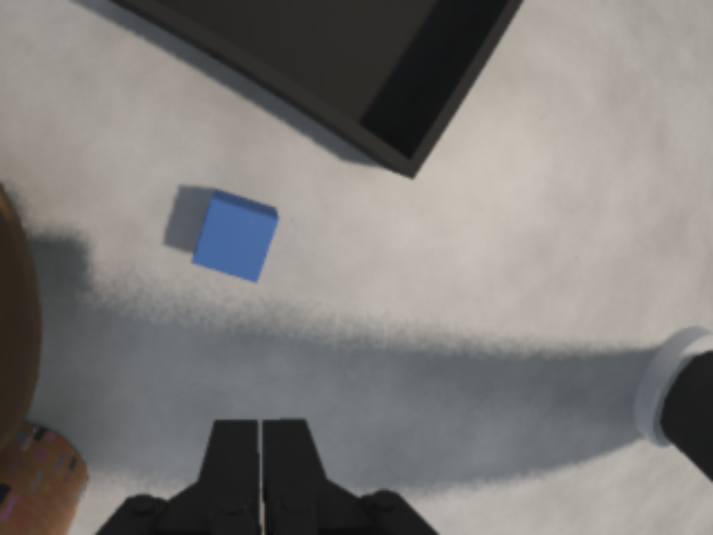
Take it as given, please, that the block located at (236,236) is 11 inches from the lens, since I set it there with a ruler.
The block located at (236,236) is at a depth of 11 inches.
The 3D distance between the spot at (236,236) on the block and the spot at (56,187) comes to 5 inches.
